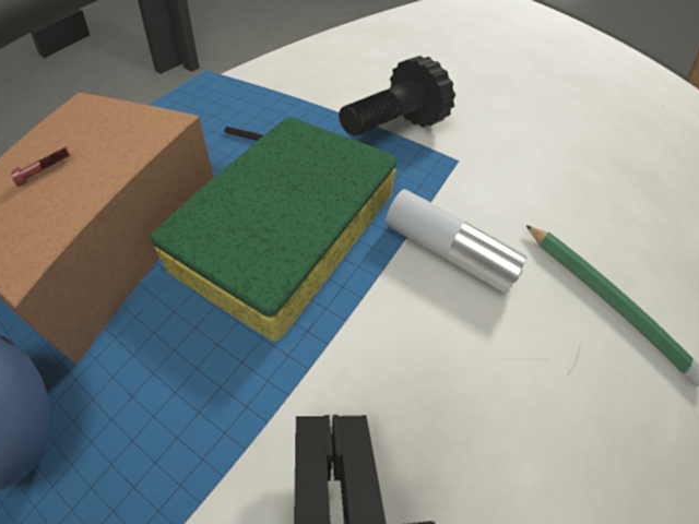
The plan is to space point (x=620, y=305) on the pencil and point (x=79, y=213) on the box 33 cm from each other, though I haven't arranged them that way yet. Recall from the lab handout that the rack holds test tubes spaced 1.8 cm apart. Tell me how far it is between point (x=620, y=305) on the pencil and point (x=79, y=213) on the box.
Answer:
roughly 26.1 cm
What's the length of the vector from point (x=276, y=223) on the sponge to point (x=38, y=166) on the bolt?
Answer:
Looks like 11.9 cm.
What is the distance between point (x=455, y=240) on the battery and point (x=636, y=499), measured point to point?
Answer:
~15.2 cm
